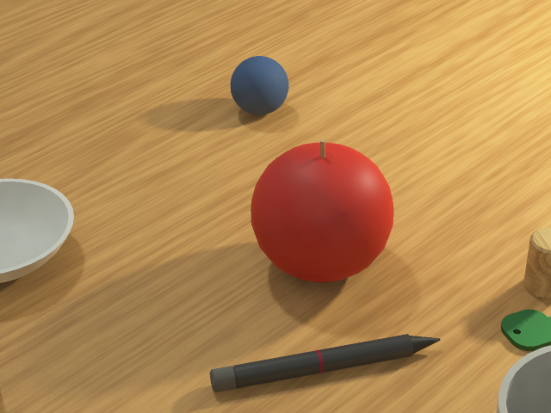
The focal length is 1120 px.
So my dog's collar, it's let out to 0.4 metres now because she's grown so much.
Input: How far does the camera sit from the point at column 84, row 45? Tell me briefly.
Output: Maybe 0.854 metres.
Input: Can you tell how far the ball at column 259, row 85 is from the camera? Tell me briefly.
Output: 0.741 metres from the camera.
